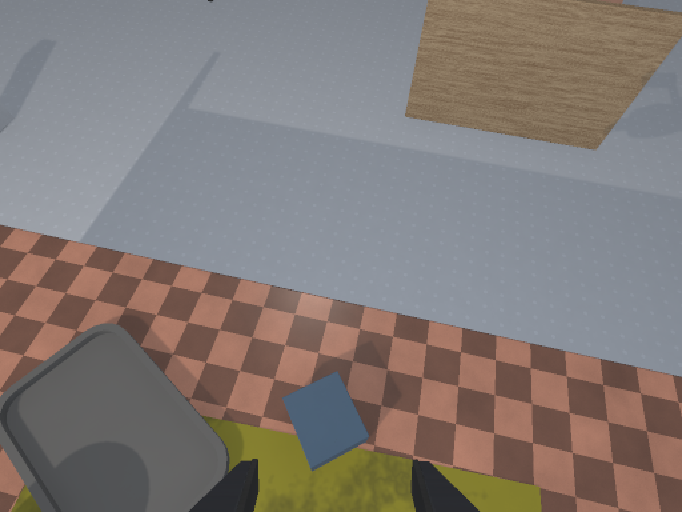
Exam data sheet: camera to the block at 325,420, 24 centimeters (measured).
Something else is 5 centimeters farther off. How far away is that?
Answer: 29 centimeters
